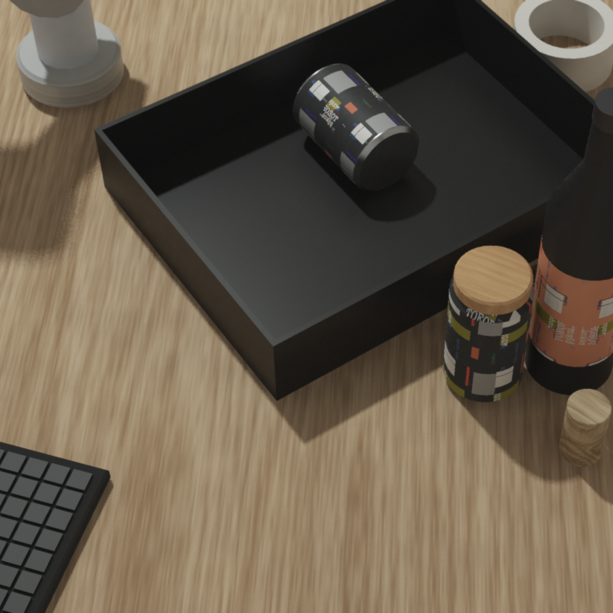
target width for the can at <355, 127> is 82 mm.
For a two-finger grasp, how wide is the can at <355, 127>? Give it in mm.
72 mm

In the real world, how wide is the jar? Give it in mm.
65 mm

